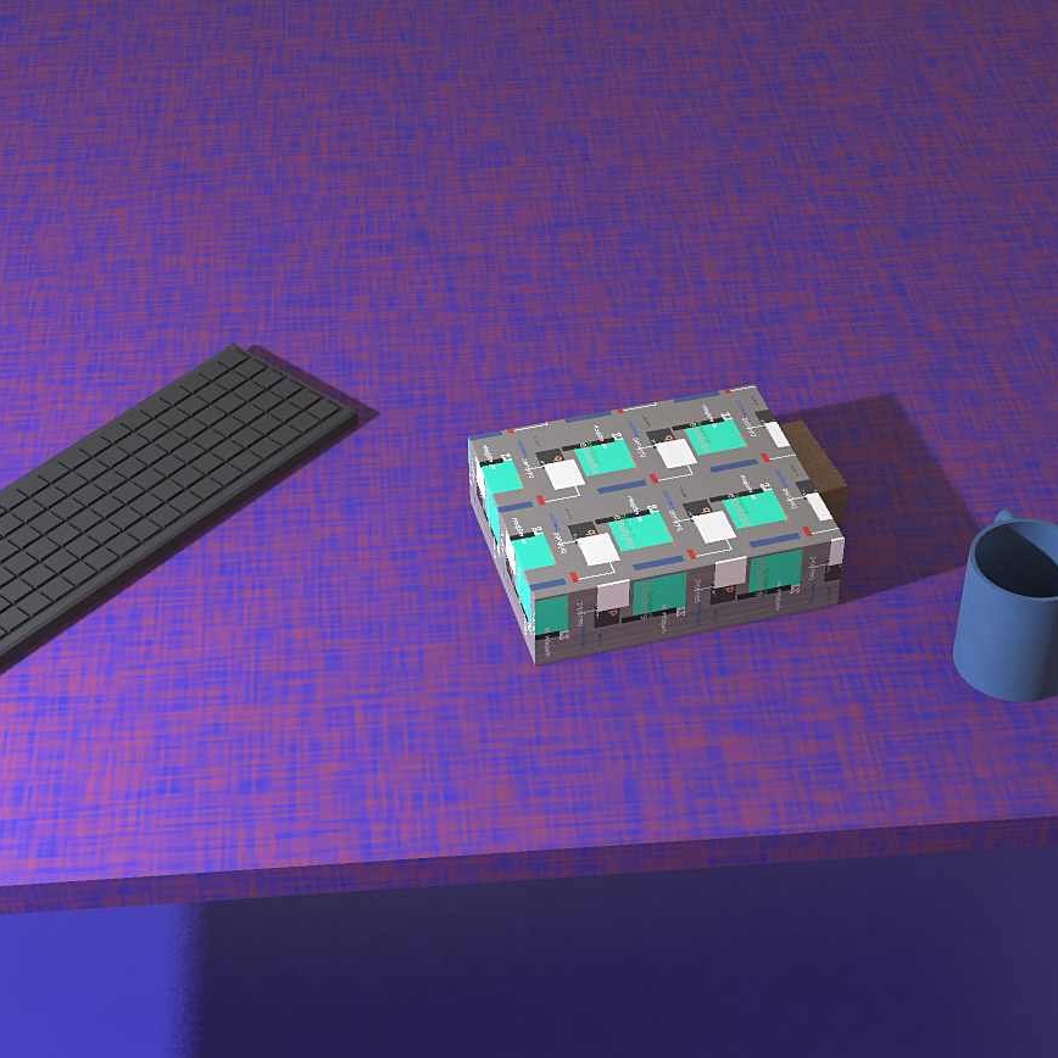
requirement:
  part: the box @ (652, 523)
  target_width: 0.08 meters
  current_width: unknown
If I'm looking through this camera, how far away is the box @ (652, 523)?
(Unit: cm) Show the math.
Real span ≈ 21.4 cm
Endpoints: (492, 553), (815, 488)
Span in pixels = √((815 - 492)² + (553 - 488)²) = 329 px
Focal length ≈ 2170 px
Distance from the camera = focal length × real span / span in pixels = 2170 × 21.4 / 329 = 141.1 cm
